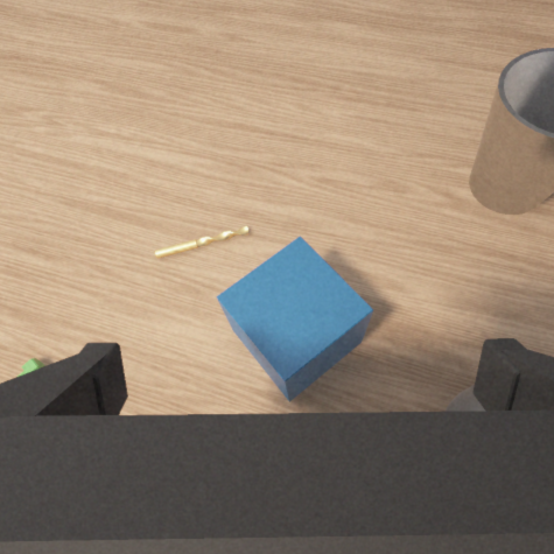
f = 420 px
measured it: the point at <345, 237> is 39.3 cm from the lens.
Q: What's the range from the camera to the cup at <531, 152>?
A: About 31.4 cm
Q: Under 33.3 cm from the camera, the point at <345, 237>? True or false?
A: False
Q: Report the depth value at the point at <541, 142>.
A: About 30.2 cm
